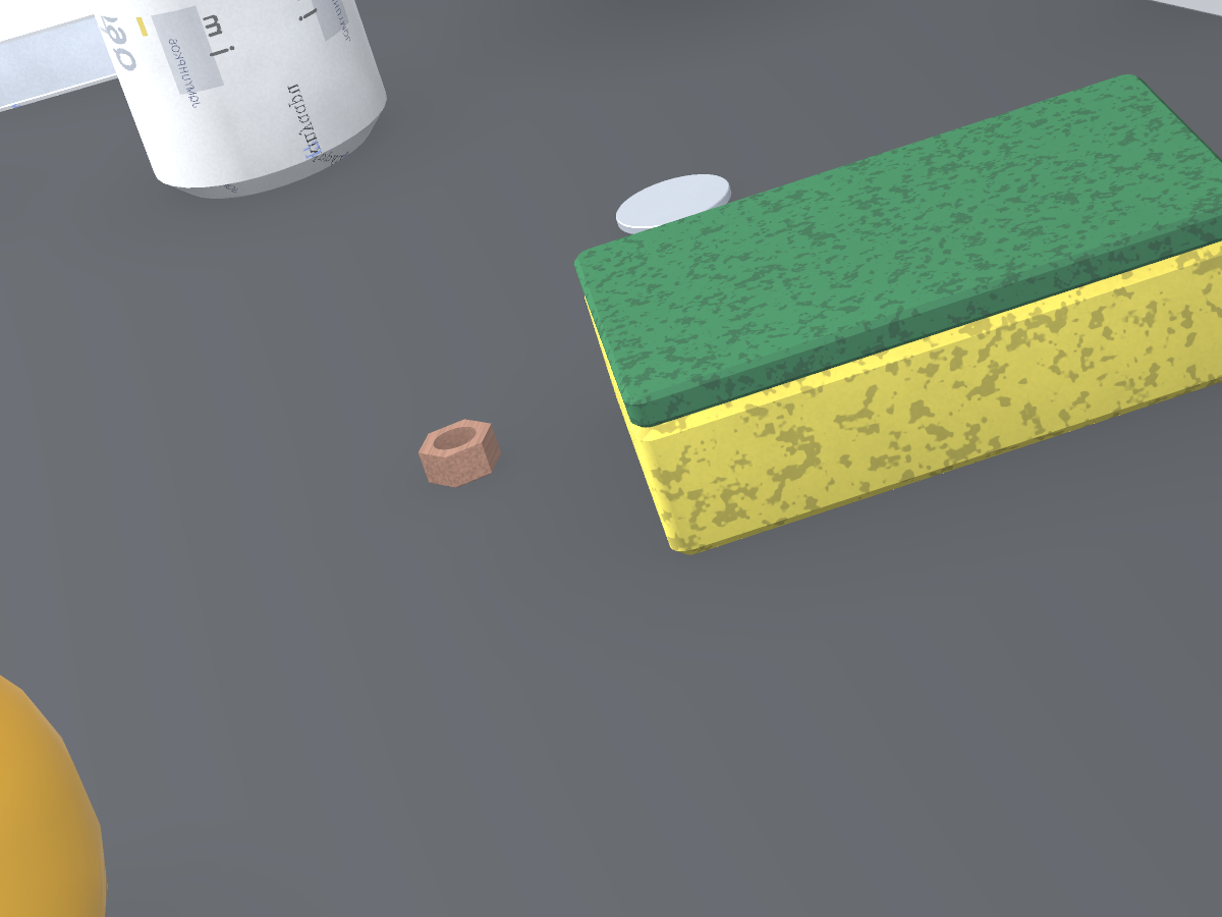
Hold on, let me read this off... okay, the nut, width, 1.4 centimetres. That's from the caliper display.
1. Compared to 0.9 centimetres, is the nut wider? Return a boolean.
true
